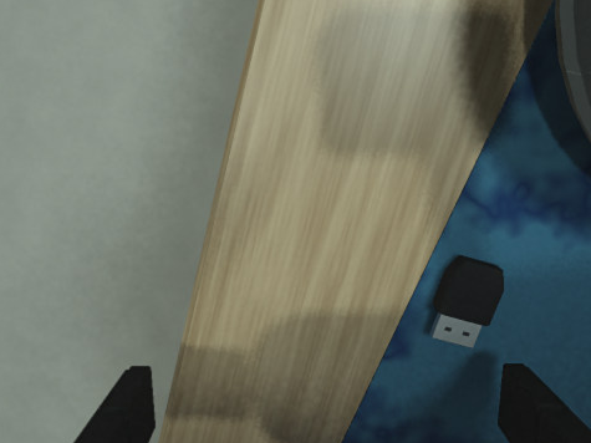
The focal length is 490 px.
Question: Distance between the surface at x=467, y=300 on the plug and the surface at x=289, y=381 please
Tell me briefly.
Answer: About 2.6 inches, straight-line.

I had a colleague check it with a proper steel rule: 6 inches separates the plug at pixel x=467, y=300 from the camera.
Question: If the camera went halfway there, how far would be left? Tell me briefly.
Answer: It works out to 3 inches.

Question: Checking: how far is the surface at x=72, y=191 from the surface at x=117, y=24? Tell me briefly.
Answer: It comes to 10.8 inches.

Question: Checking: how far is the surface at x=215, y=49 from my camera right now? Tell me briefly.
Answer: That's 30 inches.

